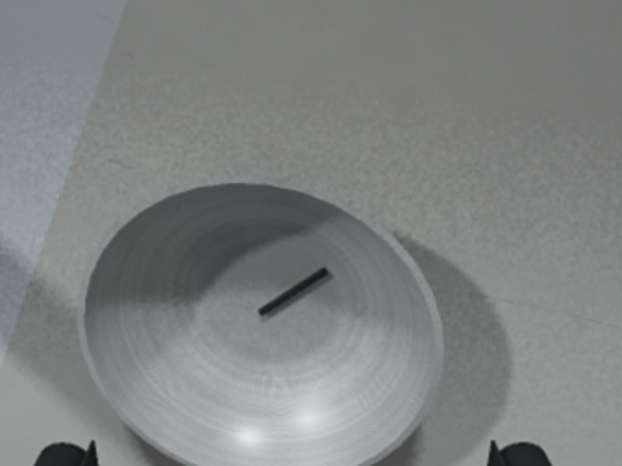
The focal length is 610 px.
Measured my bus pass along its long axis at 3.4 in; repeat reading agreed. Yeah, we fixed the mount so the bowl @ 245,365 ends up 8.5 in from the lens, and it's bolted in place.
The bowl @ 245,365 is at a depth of 8.5 in.
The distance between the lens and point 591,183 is 7.1 in.
